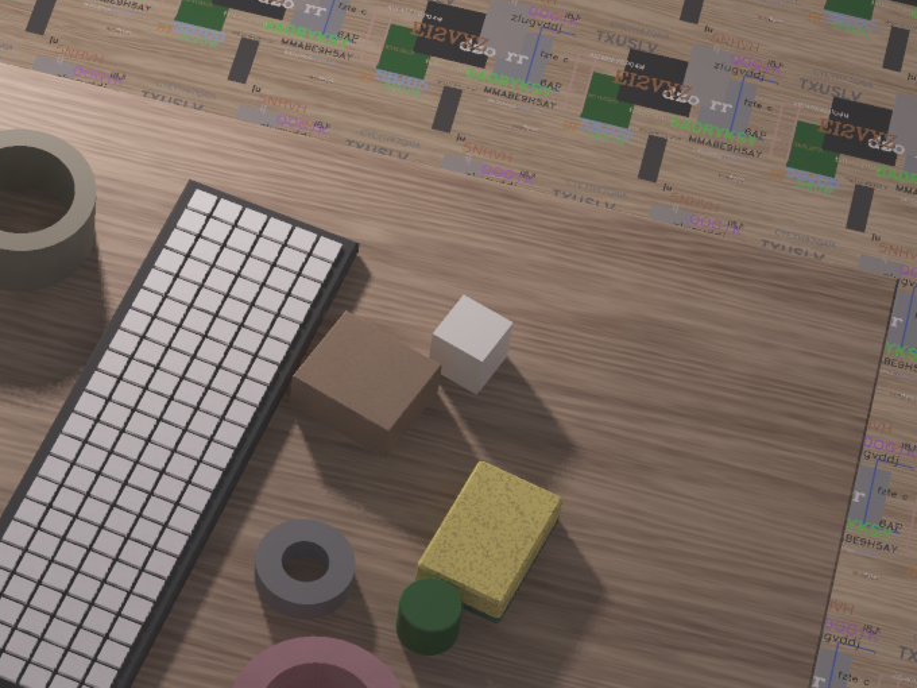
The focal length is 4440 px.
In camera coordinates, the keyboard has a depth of 299 centimetres.
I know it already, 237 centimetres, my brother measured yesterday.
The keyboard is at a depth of 237 centimetres.
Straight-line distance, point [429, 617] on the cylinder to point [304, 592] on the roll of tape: 7 centimetres.
